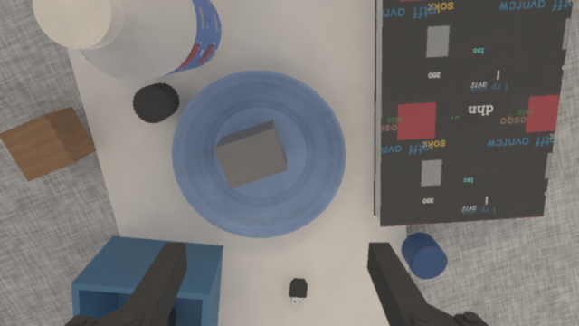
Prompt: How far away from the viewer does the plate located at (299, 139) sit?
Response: 14.5 in

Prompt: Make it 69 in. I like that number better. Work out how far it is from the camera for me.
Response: 14.5 in

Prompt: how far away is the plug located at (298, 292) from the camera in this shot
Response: 16.2 in

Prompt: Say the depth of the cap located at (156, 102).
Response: 12.9 in

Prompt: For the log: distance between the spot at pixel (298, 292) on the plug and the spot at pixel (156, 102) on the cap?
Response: 9.3 in

